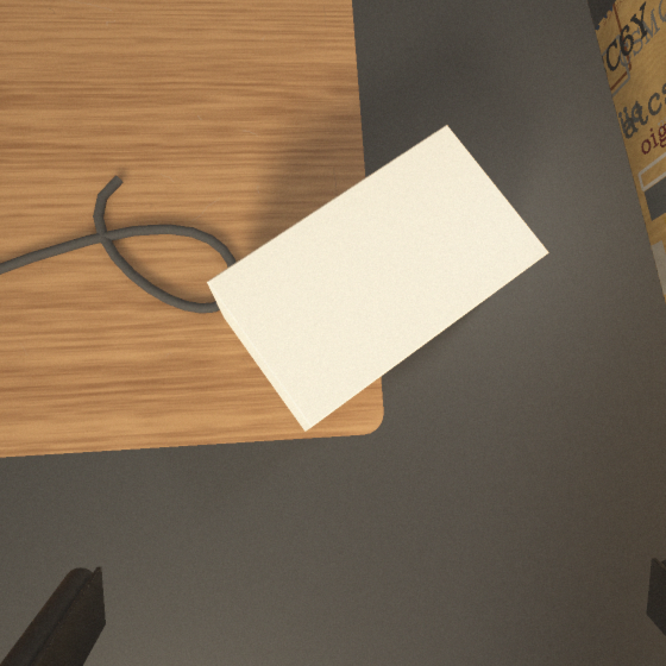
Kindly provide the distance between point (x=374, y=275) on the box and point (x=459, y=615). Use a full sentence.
Going straight from point (x=374, y=275) on the box to point (x=459, y=615) covers 21.4cm.
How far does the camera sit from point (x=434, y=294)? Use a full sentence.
The depth of point (x=434, y=294) is 29.5cm.
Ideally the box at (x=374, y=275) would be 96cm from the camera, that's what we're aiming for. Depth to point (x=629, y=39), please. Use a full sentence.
Measured from the camera, point (x=629, y=39) is 60.8cm away.
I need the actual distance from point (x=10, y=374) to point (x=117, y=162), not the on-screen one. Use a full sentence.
The vector from point (x=10, y=374) to point (x=117, y=162) has a length of 15.2cm.
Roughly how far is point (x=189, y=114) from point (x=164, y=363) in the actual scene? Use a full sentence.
Between point (x=189, y=114) and point (x=164, y=363), the distance is 17.2cm.
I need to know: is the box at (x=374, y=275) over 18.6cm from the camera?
Yes
